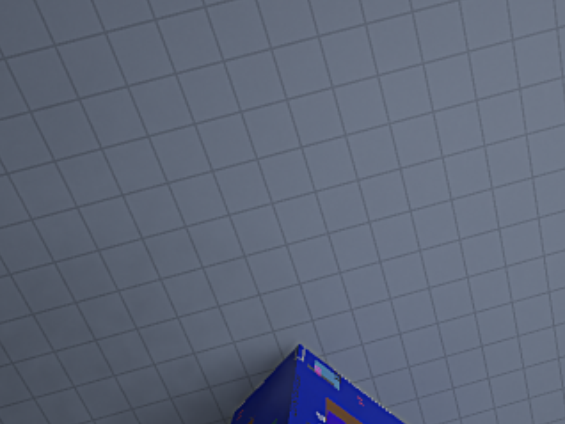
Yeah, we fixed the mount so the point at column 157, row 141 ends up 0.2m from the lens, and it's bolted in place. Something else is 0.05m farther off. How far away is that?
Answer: 0.25m
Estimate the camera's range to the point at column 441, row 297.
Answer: 0.199m
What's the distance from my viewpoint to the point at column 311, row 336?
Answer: 0.208m
